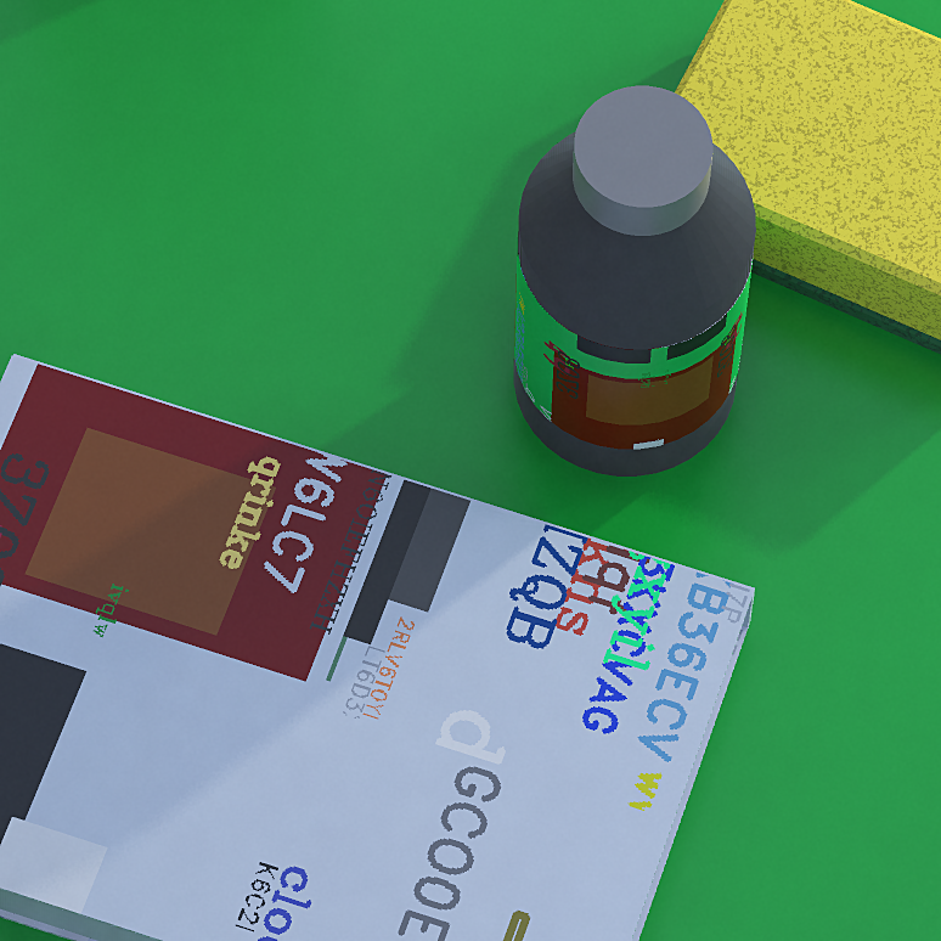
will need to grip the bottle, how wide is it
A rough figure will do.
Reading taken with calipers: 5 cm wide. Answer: 5 cm
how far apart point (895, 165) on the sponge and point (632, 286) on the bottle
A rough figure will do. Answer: roughly 10 cm
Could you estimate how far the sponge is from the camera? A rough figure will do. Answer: roughly 112 cm
